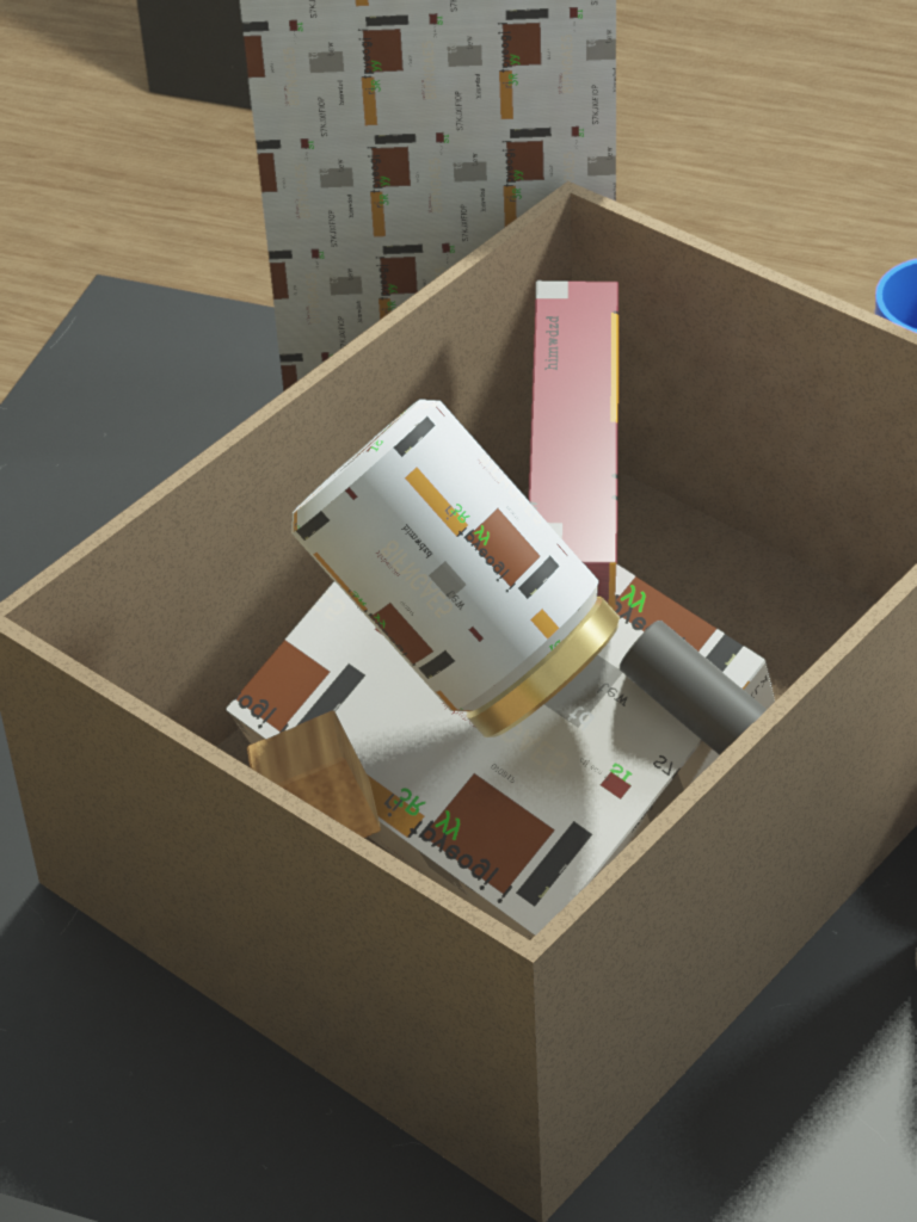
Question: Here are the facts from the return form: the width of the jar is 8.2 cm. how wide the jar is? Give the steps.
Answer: Actual size ≈ 8.2 cm, as given
There's nothing to calculate: the width is 8.2 cm.
